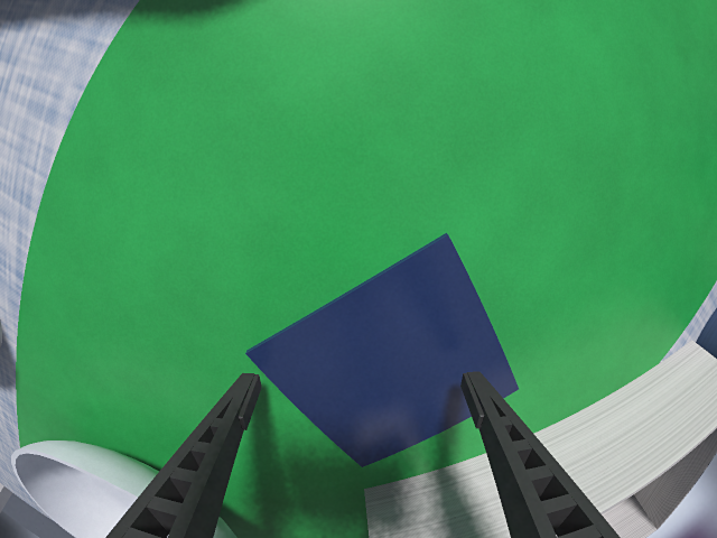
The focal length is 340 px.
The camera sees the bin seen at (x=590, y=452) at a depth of 11.5 centimeters.
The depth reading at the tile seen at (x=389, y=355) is 11.2 centimeters.
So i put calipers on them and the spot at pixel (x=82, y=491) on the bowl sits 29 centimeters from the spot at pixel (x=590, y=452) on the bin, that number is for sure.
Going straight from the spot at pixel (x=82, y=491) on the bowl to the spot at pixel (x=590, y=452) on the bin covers 29 centimeters.
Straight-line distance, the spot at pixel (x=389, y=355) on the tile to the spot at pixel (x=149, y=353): 8.9 centimeters.
